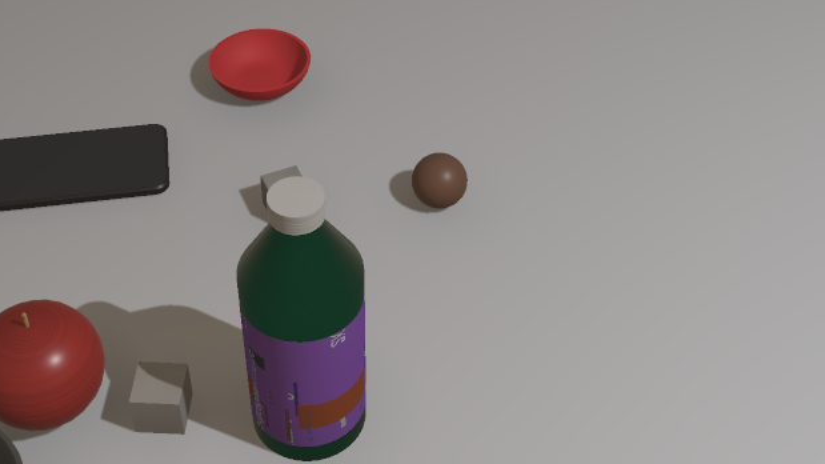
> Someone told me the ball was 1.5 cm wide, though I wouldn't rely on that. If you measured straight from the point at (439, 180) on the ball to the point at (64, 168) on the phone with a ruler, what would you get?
Around 27.7 cm.
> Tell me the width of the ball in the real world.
Something like 3.9 cm.
